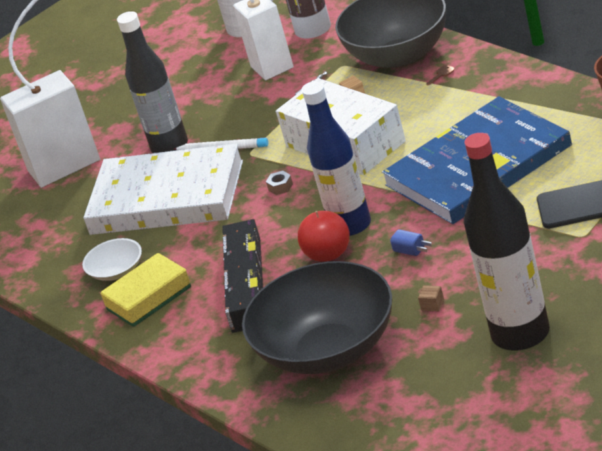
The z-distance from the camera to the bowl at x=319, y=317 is 276 cm.
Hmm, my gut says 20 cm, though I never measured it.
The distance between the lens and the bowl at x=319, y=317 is 276 cm.
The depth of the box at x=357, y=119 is 300 cm.
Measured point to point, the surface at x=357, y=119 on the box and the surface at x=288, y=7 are 40 cm apart.
